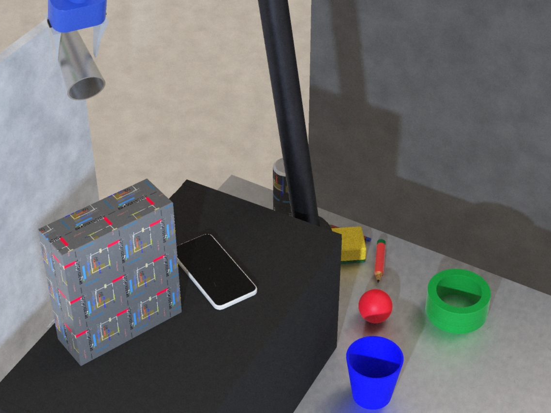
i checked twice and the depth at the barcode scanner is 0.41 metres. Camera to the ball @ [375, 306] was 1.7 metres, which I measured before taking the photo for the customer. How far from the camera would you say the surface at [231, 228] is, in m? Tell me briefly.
The depth is 1.6 metres.

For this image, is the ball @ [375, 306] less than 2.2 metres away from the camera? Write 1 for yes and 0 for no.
1

